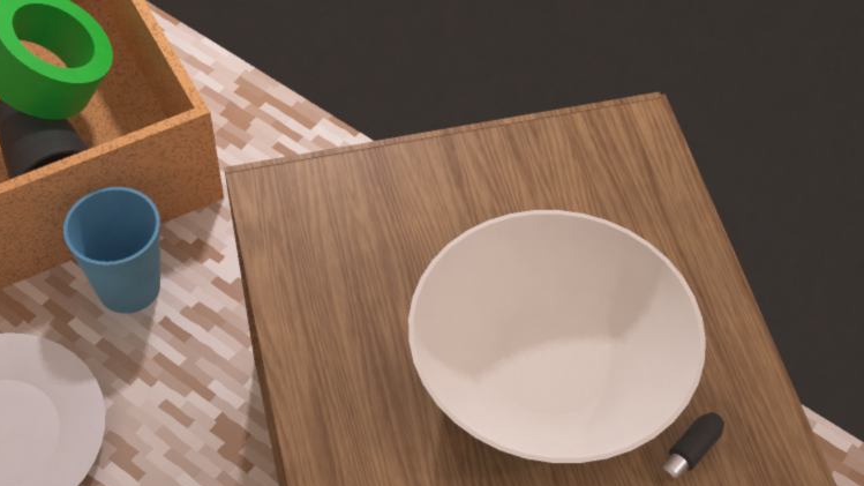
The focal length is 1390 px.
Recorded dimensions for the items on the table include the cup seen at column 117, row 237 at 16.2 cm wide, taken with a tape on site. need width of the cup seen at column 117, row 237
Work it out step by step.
Actual size ≈ 16.2 cm (from the question)
No estimate is needed, so the answer is 16.2 cm.
